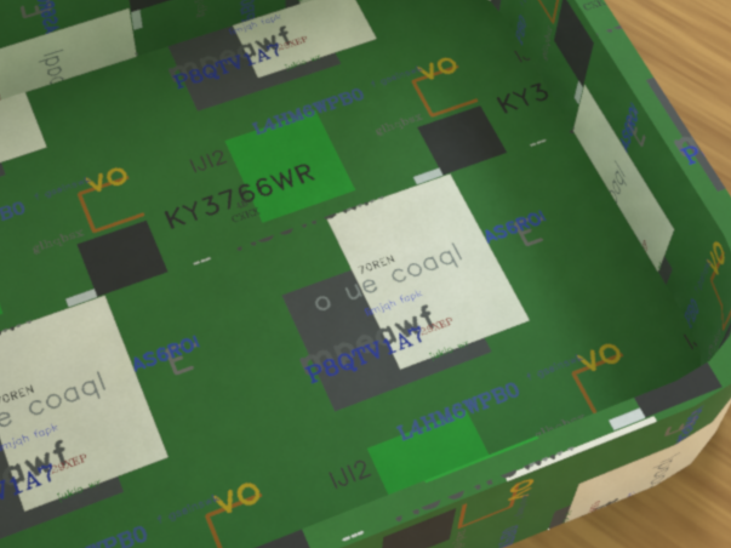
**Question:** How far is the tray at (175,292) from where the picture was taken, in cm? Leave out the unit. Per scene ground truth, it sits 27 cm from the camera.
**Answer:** 27

